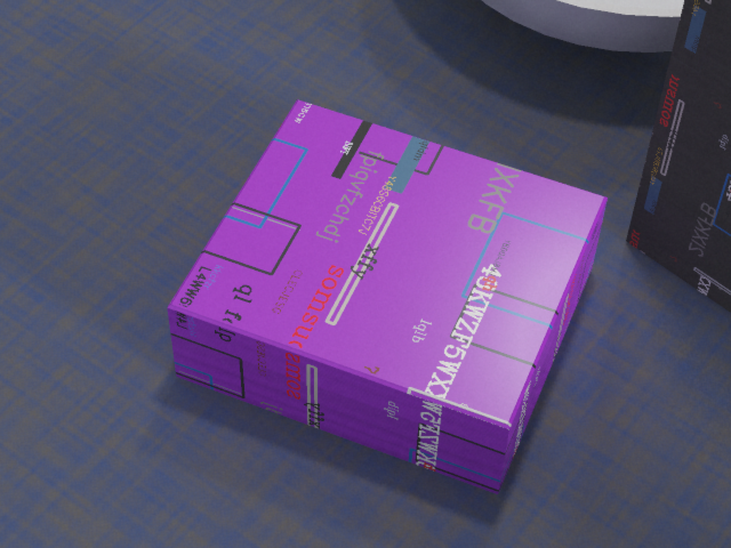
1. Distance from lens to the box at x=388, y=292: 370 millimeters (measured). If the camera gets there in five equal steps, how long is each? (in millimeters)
74 millimeters
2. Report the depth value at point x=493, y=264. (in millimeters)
about 376 millimeters
